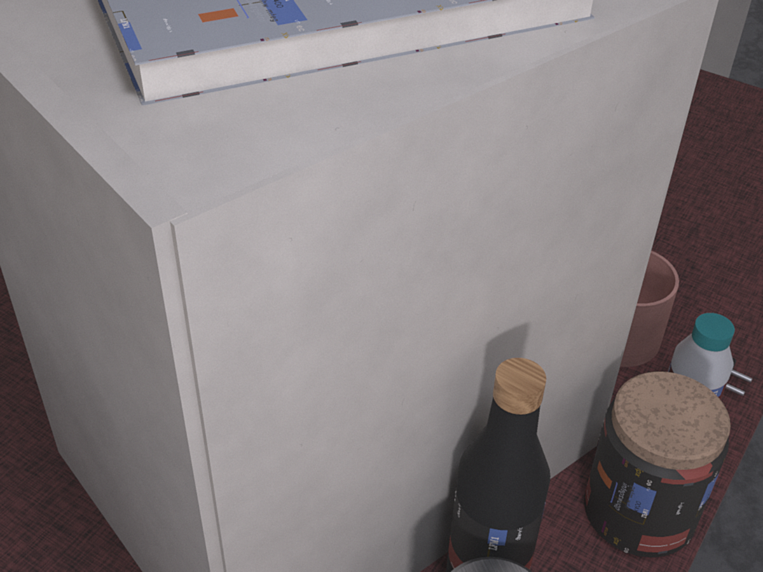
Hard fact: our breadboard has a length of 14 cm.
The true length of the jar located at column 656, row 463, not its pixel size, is 14 cm.
